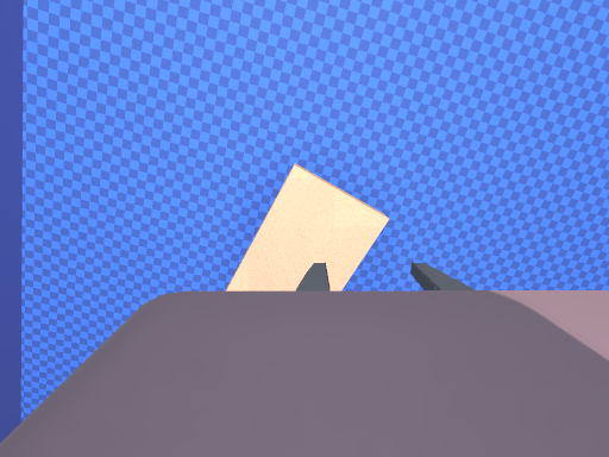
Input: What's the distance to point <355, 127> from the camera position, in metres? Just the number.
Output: 0.3
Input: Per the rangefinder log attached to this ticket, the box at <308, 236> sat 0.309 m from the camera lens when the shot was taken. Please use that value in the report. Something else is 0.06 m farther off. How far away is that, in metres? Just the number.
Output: 0.369
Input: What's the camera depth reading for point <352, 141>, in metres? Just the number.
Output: 0.304
